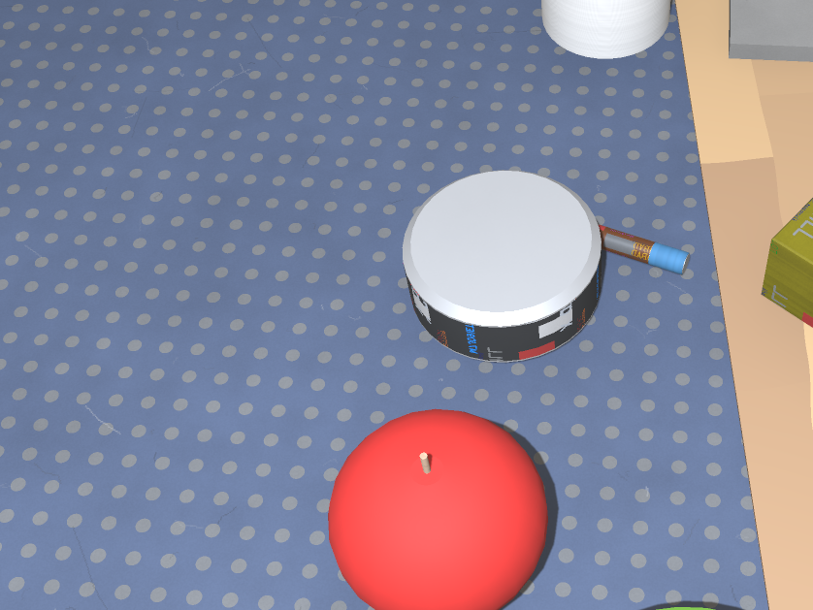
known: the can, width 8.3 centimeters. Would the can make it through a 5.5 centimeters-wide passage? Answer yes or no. no
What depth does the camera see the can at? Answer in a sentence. The camera sees the can at a depth of 50.9 centimeters.
